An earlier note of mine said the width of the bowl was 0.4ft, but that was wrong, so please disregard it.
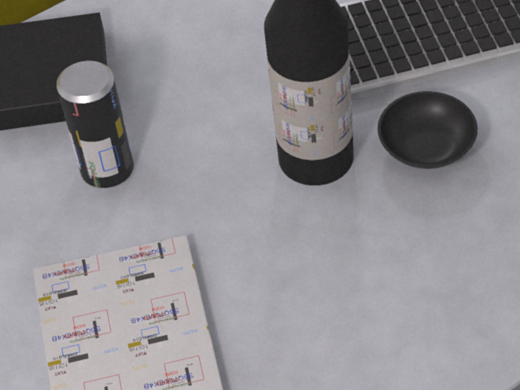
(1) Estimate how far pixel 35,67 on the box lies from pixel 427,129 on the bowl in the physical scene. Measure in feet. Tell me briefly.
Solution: The Euclidean distance from pixel 427,129 on the bowl to pixel 35,67 on the box measures 1.3ft.
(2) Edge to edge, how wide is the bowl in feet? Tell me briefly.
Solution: Edge to edge, the bowl spans 0.3ft.
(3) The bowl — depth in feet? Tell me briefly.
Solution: Seen from the camera, the bowl lies at a depth of 4.9ft.
